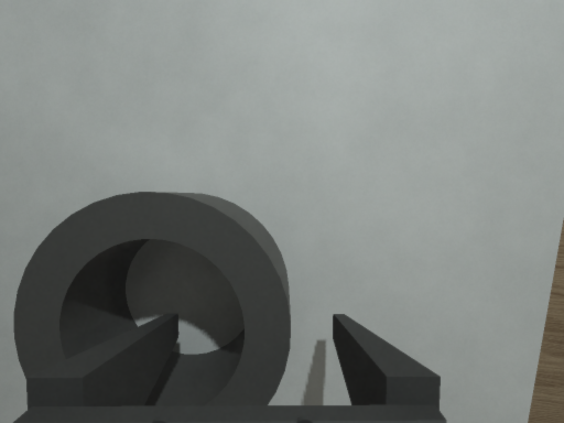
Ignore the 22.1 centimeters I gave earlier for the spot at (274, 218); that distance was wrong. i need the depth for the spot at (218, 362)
approx. 14.7 centimeters

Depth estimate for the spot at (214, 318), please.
approx. 16.3 centimeters

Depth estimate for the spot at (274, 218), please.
approx. 16 centimeters

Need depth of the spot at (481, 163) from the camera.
approx. 15.7 centimeters

